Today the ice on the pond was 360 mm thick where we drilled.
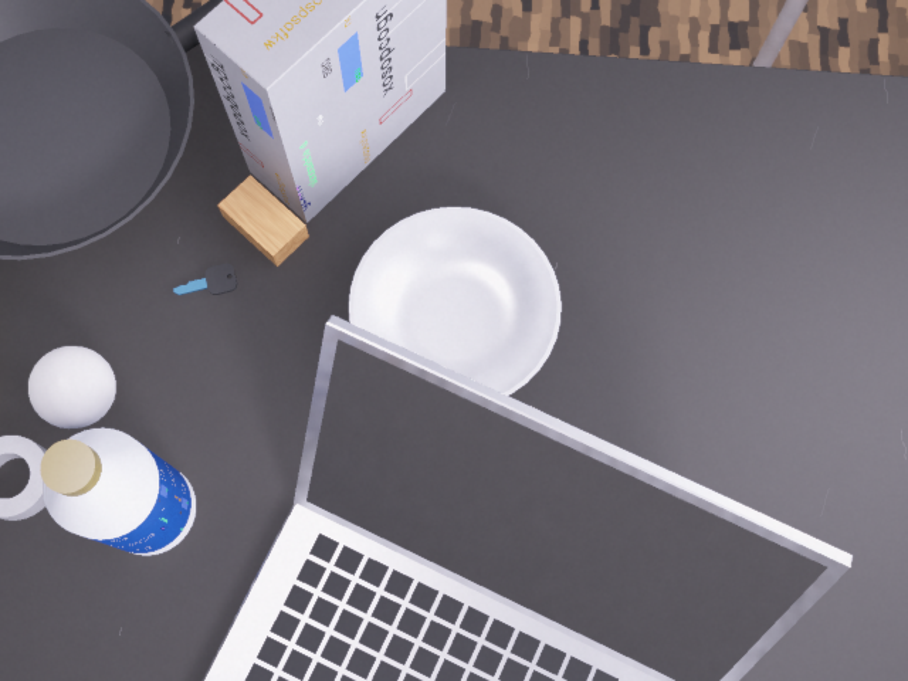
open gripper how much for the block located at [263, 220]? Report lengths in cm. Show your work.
Distance from the camera ≈ 80.3 cm
Opposite edges: (247, 238), (279, 203)
Span in pixels = √((279 - 247)² + (238 - 203)²) = 47 px
Focal length ≈ 1090 px
True span = distance from the camera × span in pixels / focal length = 80.3 × 47 / 1090 = 3.5 cm
